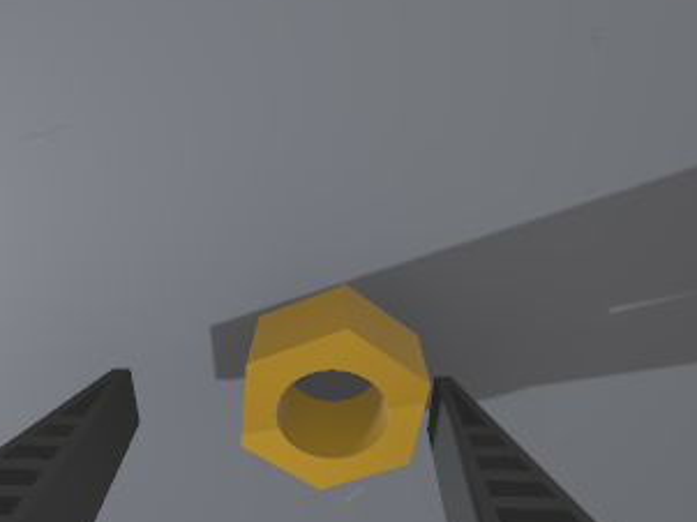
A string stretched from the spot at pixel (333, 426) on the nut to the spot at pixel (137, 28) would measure 9 cm.
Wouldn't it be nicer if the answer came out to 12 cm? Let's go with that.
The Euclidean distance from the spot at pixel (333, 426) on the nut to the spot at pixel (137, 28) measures 9 cm.
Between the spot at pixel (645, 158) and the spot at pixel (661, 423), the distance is 7 cm.
